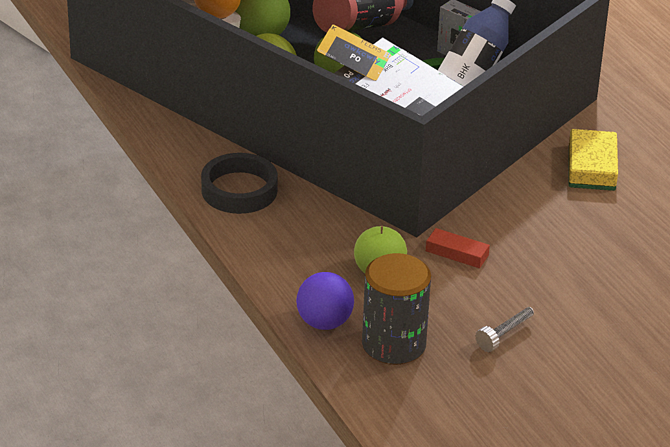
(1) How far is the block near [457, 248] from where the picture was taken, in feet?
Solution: 8.1 ft
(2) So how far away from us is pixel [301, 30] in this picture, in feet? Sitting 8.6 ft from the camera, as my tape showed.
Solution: 8.6 ft
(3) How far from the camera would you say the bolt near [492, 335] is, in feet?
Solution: 7 ft
